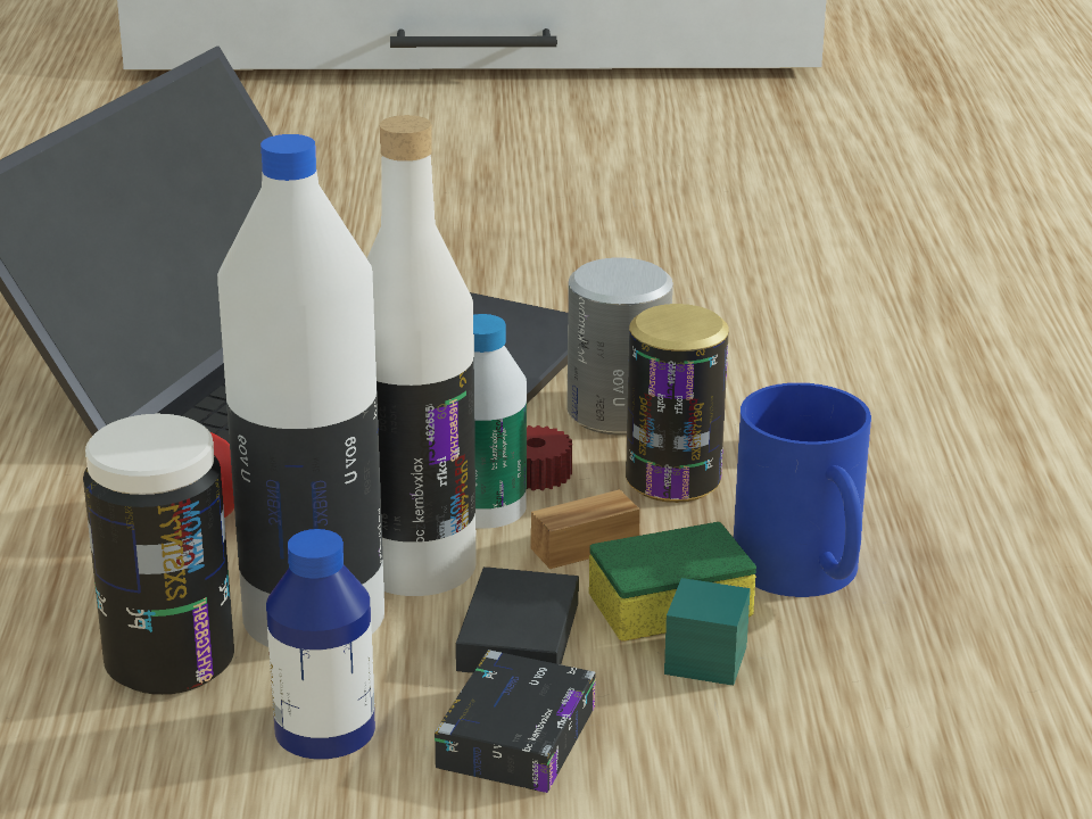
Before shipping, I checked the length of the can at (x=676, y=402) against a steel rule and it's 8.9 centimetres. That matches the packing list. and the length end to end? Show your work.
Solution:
Actual size ≈ 8.9 cm (given)
Answer: 8.9 cm
